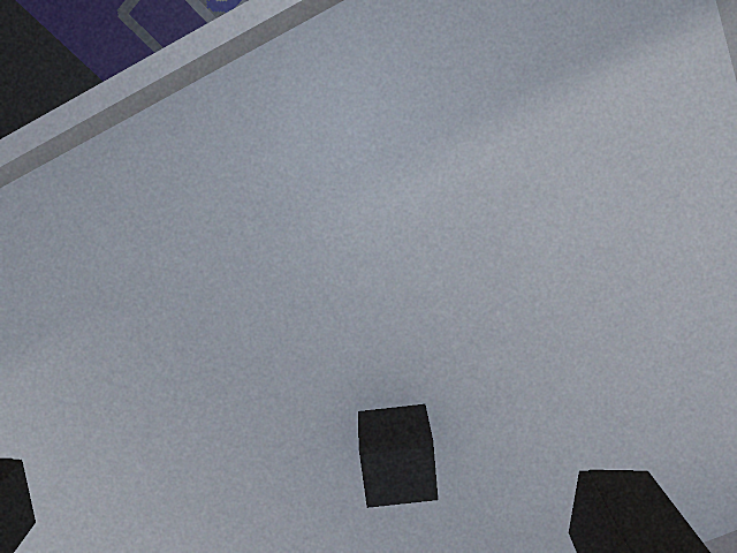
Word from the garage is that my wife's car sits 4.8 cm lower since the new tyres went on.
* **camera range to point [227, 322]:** 19.3 cm.
